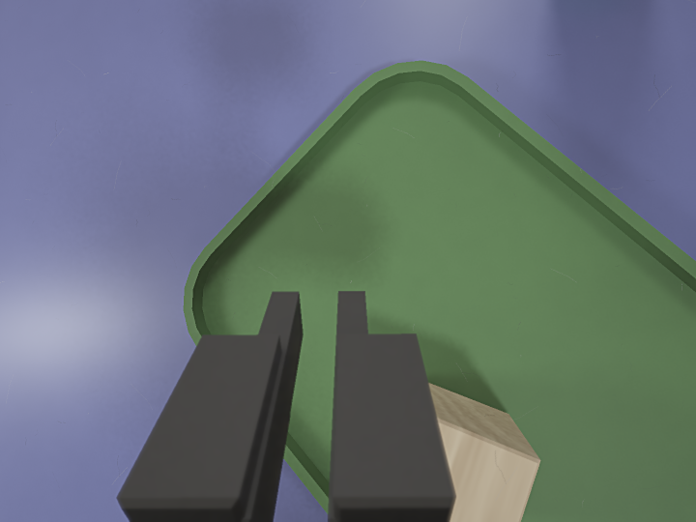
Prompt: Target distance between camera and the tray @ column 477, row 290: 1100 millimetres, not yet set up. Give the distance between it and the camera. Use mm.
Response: ~167 millimetres.

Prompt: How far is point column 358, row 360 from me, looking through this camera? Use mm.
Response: ~77 millimetres.

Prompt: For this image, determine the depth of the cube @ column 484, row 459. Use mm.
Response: ~119 millimetres.

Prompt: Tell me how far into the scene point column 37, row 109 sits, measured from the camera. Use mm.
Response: ~235 millimetres.

